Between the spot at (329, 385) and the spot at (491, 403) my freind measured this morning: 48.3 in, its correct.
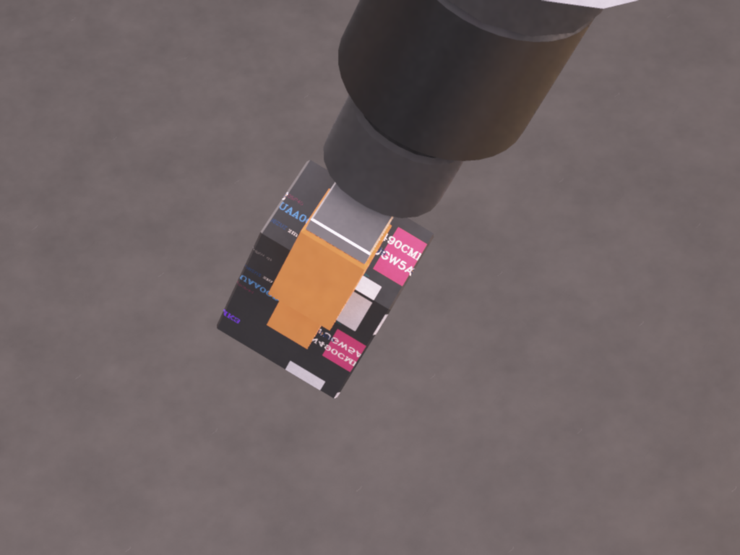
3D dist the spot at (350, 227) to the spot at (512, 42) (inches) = 3.5
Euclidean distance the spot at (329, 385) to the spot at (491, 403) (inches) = 48.3
